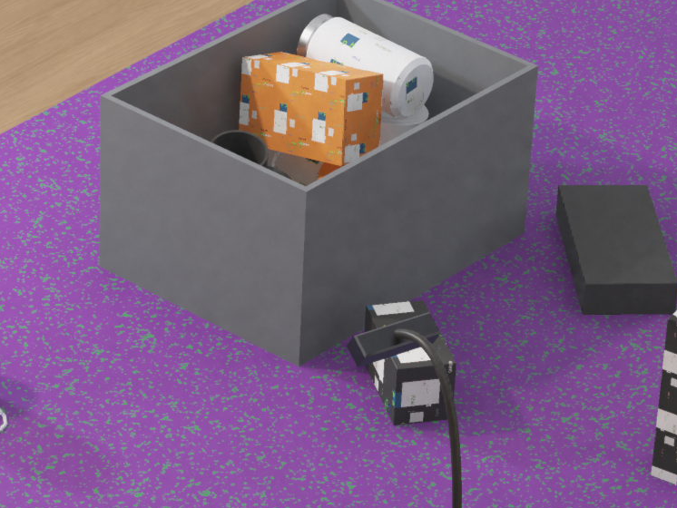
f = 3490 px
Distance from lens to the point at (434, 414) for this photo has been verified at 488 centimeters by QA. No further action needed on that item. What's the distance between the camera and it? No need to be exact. 488 centimeters.
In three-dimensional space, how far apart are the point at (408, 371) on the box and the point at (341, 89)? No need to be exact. Approximately 51 centimeters.
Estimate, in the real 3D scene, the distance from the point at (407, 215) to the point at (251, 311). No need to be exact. Approximately 27 centimeters.
